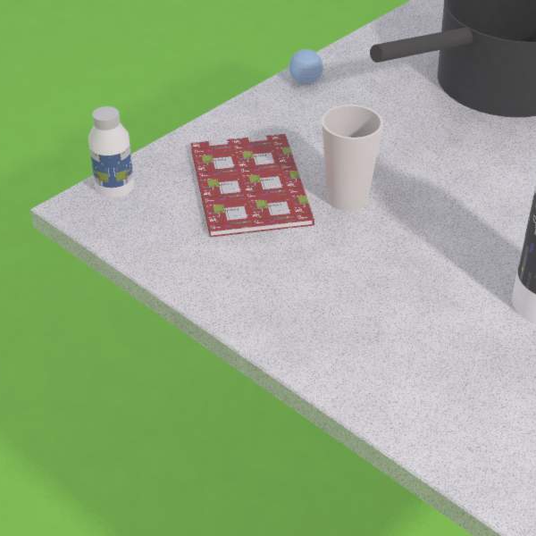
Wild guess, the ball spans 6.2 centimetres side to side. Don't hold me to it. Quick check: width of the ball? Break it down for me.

Distance ≈ 141.1 cm
Endpoints: (294, 55), (317, 78)
Apparent size = sqrt((317 - 294)^2 + (78 - 55)^2) = 33 px
Focal length ≈ 1020 px
Physical size = distance * apparent size / focal length = 141.1 * 33 / 1020 = 4.6 cm
